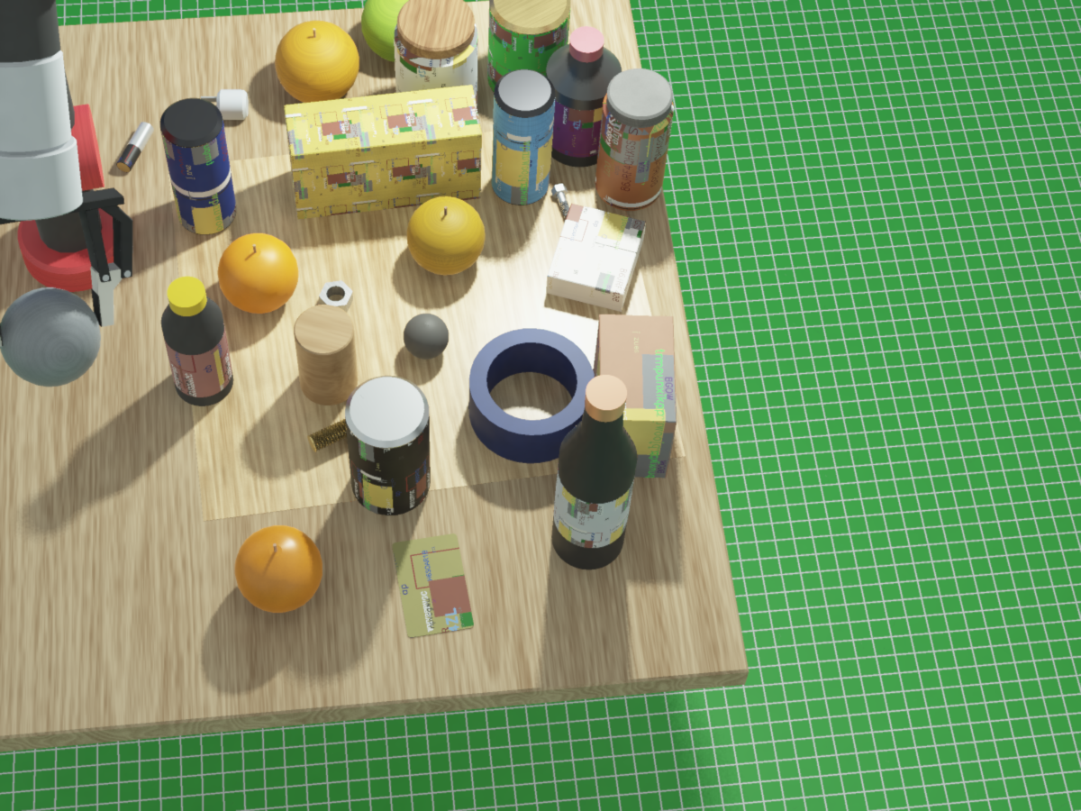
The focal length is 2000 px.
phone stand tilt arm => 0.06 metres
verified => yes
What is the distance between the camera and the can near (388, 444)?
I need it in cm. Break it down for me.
Real size ≈ 6.4 cm
Edge pixels: (347, 446), (428, 445)
Apparent size = sqrt((428 - 347)^2 + (446 - 445)^2) = 81 px
Distance from the camera = focal length * real size / apparent size = 2000 * 6.4 / 81 = 158.0 cm
